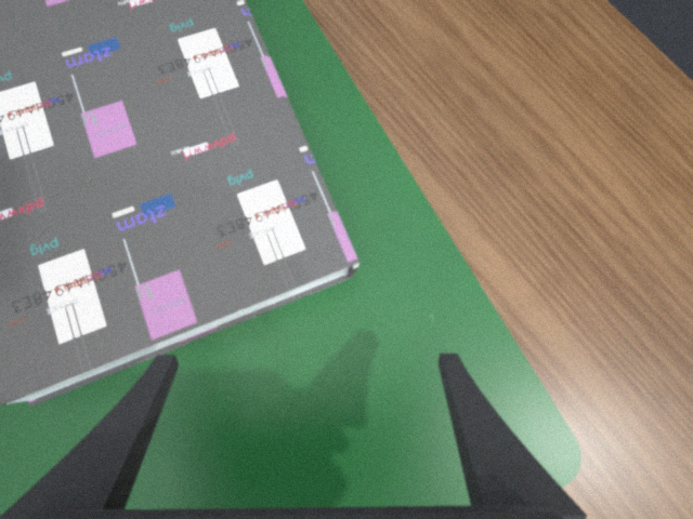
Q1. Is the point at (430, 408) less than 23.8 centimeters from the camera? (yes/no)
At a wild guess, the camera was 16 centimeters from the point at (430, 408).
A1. Yes.

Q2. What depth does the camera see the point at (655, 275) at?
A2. ~17.2 centimeters.

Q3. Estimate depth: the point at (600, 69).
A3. ~19.4 centimeters.

